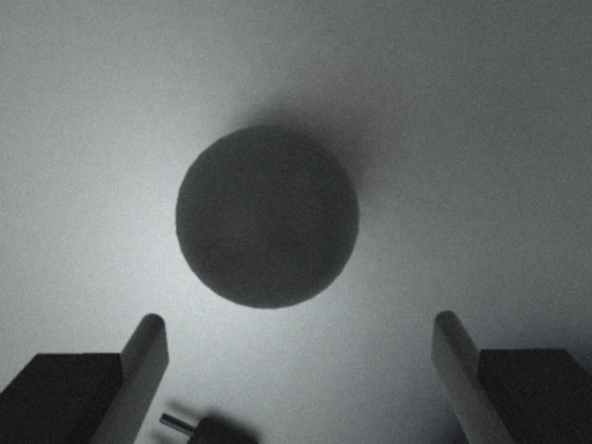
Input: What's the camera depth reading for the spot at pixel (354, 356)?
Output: Depth: 210 millimetres.
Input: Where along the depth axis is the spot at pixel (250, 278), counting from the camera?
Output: The depth is 136 millimetres.
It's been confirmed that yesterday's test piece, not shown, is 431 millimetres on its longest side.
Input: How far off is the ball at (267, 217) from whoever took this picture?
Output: I'd say 130 millimetres.
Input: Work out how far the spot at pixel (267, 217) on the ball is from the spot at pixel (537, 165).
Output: About 121 millimetres, straight-line.
